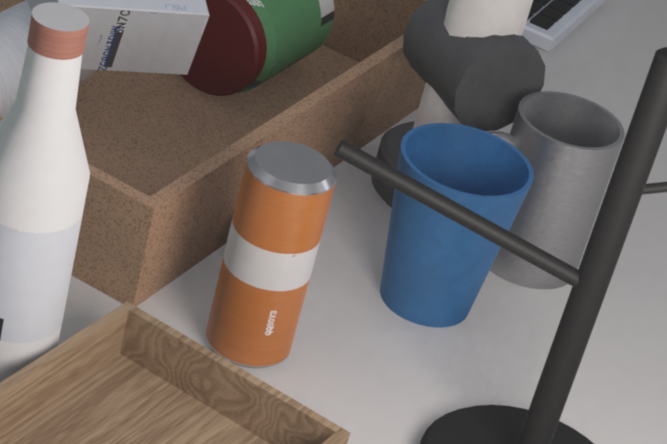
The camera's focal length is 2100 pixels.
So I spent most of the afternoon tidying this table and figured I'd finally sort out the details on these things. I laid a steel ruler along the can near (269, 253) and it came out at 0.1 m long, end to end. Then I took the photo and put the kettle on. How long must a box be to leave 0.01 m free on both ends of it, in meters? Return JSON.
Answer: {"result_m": 0.12}
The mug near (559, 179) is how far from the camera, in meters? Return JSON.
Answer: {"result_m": 0.97}
